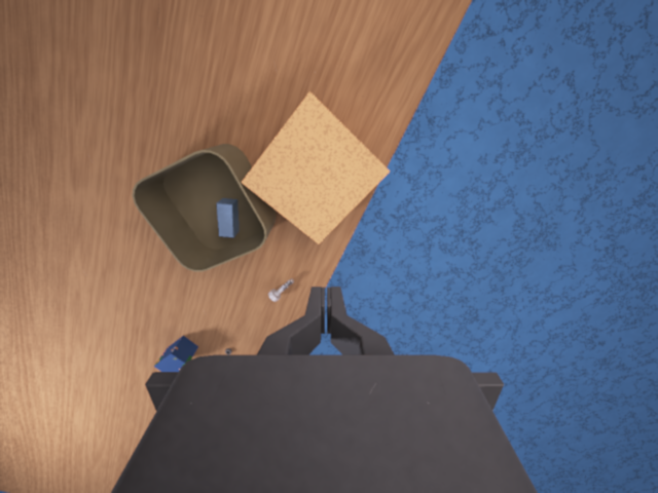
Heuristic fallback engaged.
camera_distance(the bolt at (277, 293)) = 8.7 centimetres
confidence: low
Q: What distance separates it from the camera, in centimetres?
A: 55.2 centimetres.
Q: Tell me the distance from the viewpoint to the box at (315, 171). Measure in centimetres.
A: 38.3 centimetres.
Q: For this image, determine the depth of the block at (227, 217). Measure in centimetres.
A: 46.4 centimetres.
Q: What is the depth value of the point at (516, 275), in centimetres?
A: 132.5 centimetres.
